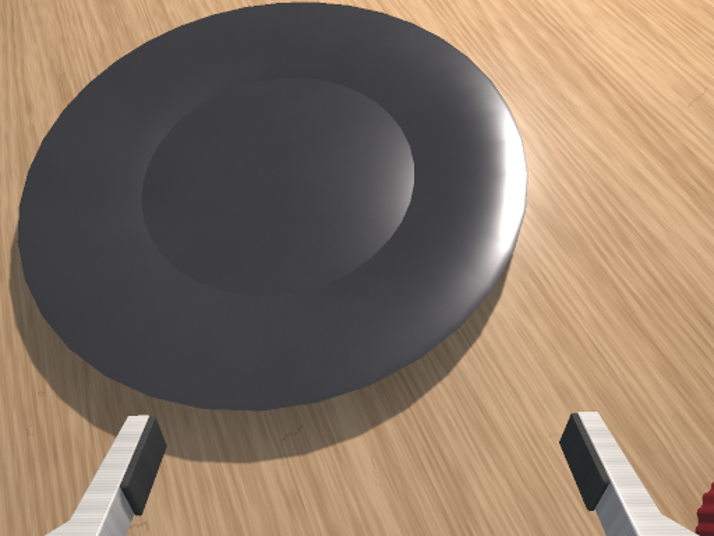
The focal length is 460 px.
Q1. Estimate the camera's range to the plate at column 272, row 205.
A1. 21 cm

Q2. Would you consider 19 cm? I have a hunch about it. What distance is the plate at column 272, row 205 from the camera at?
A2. 21 cm

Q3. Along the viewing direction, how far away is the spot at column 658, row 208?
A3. 21 cm

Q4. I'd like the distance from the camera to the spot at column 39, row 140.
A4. 24 cm

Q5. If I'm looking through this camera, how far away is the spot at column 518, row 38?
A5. 26 cm

